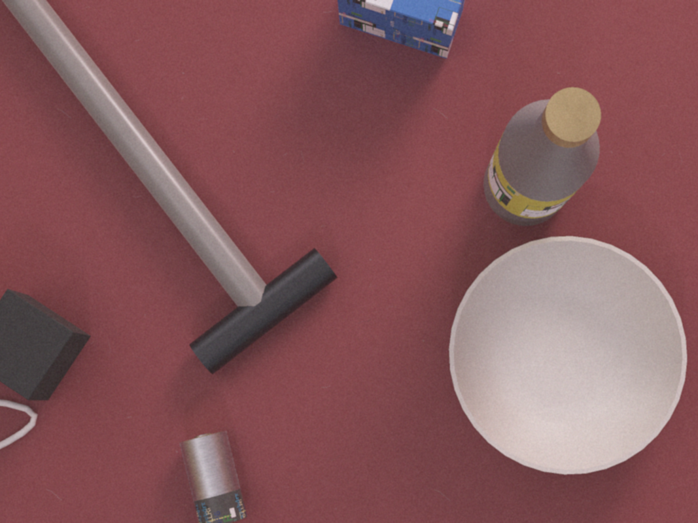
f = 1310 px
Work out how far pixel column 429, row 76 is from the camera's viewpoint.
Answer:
94.7 cm
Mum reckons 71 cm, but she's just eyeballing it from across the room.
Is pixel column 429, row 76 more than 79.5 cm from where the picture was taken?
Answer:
yep
